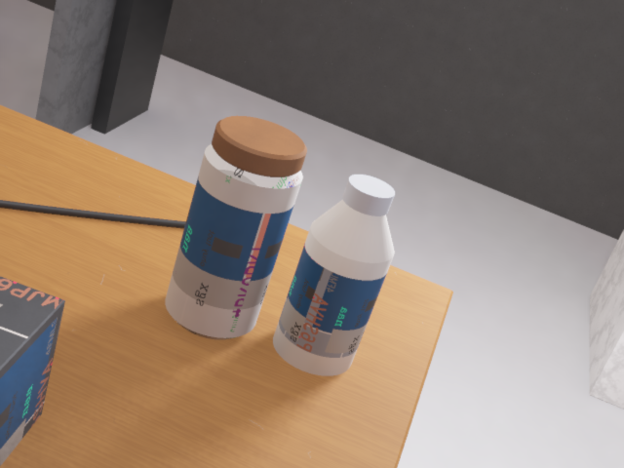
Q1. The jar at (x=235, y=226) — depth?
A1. Roughly 21.6 inches

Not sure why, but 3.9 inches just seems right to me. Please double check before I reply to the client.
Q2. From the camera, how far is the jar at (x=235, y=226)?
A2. Roughly 21.6 inches

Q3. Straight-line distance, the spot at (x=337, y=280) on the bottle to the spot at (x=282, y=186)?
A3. Roughly 2.7 inches

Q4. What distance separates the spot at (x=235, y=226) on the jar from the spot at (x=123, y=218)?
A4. Roughly 6.7 inches

